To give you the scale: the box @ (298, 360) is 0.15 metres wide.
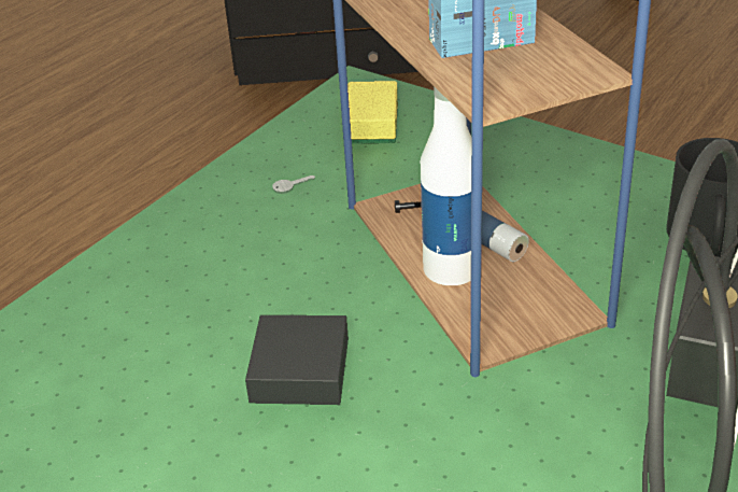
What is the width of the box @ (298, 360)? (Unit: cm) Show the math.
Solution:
True size ≈ 15.0 cm, as given
So the width is 15.0 cm.
